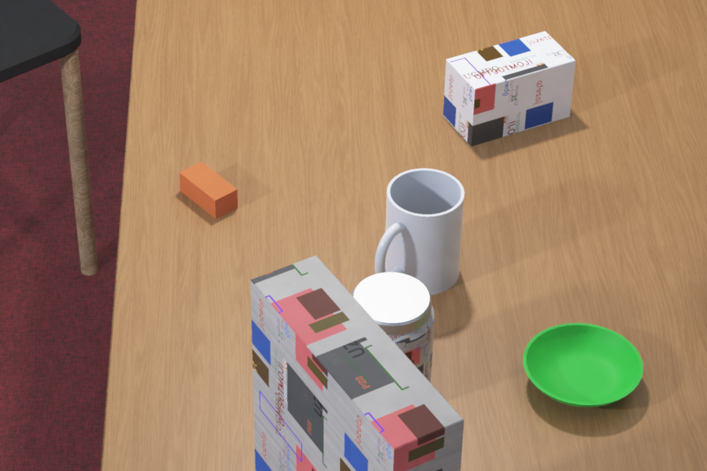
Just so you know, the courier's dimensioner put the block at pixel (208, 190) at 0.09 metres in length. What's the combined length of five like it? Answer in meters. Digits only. 0.45
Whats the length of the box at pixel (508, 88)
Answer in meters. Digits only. 0.19
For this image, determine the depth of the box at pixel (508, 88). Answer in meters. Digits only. 2.73
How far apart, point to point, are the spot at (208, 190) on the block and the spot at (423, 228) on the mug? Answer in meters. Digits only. 0.34
